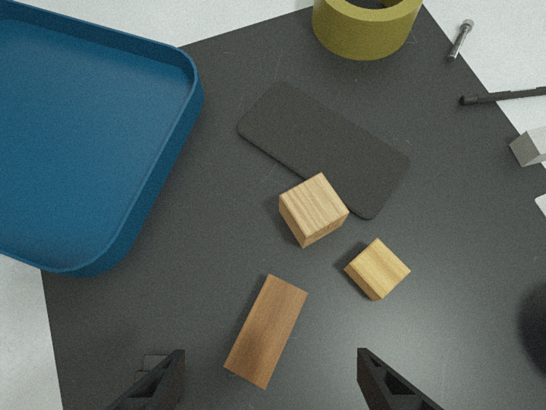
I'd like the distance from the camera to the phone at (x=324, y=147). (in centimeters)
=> 31.5 cm.
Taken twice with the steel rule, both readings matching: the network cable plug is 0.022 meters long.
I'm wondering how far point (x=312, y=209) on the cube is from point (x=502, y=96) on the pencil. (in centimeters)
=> 22.9 cm.
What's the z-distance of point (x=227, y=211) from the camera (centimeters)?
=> 30.4 cm.
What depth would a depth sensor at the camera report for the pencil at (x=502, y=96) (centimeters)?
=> 33.2 cm.
